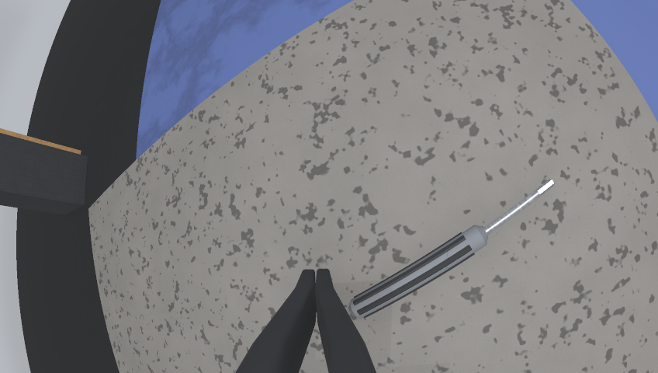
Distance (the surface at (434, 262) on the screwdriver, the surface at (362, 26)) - 15.2 centimetres
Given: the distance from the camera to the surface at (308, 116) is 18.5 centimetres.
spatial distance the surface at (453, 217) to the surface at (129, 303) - 27.6 centimetres
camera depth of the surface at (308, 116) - 18.5 centimetres
